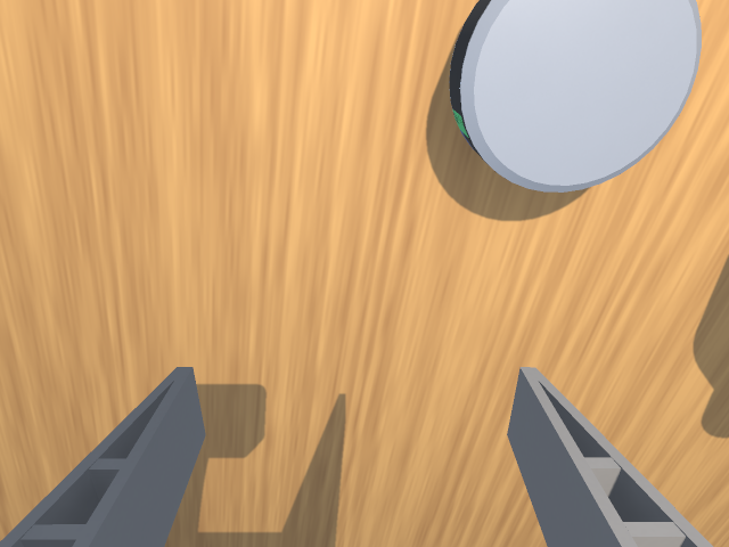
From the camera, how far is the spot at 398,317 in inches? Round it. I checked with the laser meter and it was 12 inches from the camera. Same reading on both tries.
12

